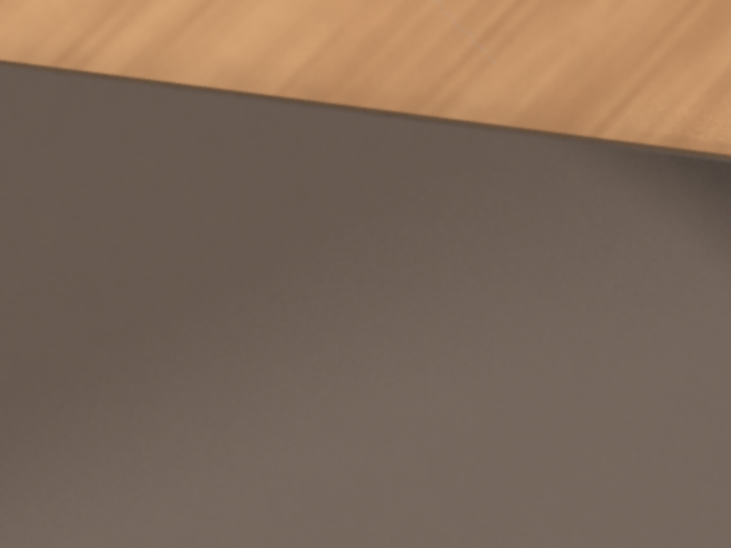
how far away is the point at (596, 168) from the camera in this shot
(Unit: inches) The camera is 13.7 in from the point at (596, 168).
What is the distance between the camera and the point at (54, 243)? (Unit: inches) Around 13.3 in.
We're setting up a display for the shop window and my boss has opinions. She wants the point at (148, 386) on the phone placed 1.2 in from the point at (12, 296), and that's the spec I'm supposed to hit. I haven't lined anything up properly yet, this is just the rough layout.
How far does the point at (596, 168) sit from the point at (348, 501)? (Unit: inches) Close to 2.2 in.
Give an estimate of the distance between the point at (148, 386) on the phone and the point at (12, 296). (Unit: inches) My estimate is 0.8 in.
